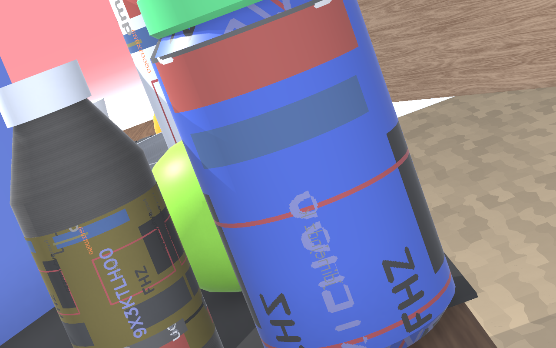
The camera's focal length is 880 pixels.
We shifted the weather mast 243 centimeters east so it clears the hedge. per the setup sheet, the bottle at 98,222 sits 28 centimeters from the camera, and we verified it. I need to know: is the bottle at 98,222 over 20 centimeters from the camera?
Yes
